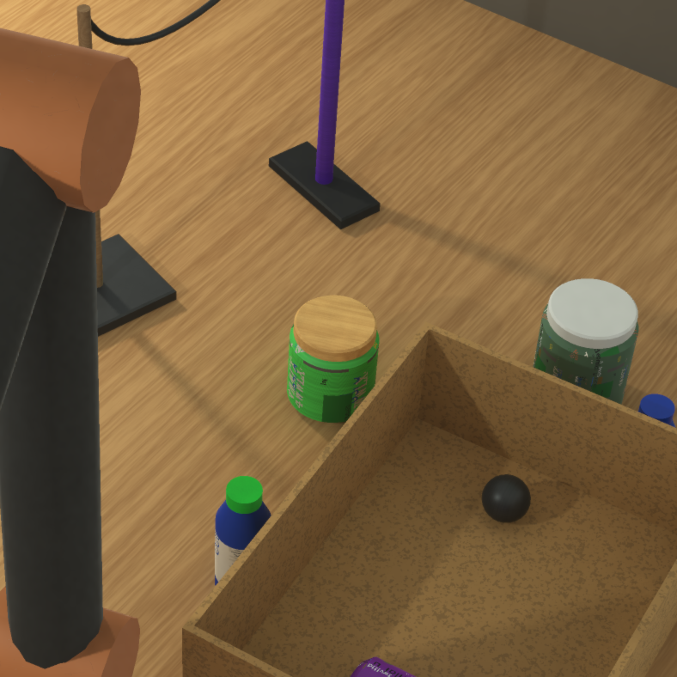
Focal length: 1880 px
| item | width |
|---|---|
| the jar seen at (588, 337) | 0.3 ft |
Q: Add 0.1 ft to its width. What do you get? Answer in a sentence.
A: That would be 0.4 ft.
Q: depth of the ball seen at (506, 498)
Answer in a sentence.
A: That's 5.8 ft.
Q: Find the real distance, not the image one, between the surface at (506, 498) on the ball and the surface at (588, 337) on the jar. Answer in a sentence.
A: It comes to 0.6 ft.
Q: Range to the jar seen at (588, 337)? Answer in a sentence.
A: That's 5.9 ft.
